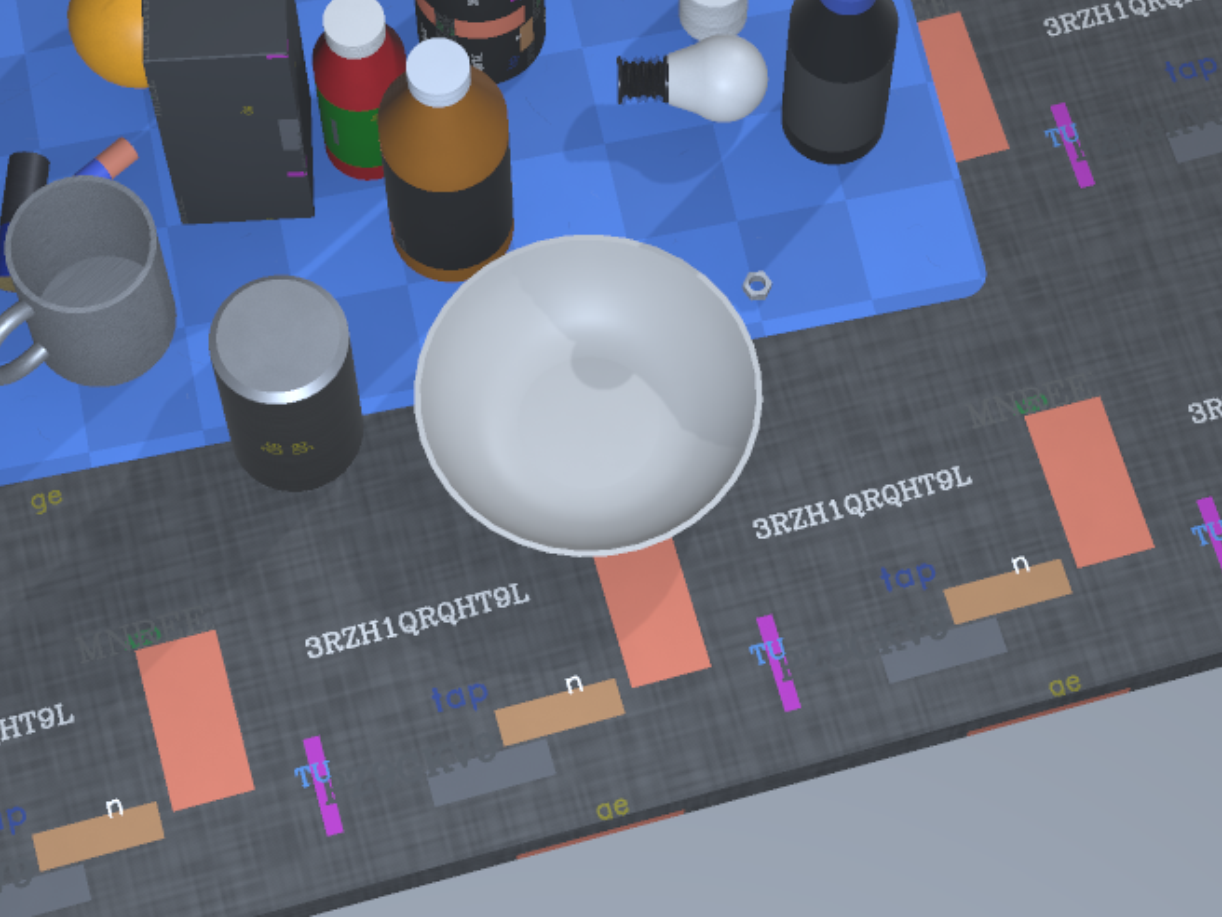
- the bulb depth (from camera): 1.91 meters.
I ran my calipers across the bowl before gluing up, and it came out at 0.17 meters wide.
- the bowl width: 0.17 meters.
